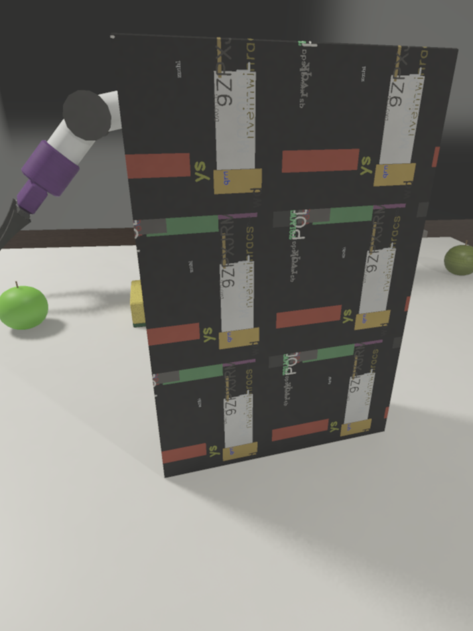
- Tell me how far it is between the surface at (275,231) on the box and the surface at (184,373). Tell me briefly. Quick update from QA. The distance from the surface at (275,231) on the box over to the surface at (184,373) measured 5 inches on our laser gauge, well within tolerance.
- 5 inches
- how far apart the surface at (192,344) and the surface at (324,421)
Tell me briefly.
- Straight line: 6.1 inches.
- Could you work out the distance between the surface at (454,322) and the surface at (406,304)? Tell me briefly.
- 13.2 inches
